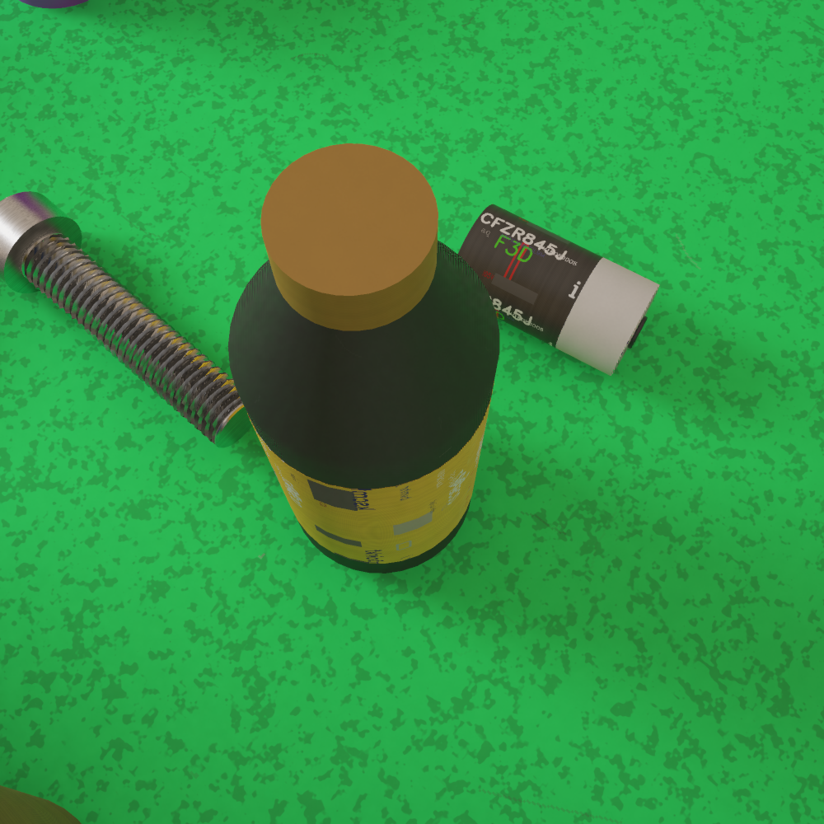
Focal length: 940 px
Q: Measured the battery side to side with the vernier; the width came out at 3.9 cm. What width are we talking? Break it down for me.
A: True size = 3.9 cm (from the question)
No estimate is needed, so the answer is 3.9 cm.
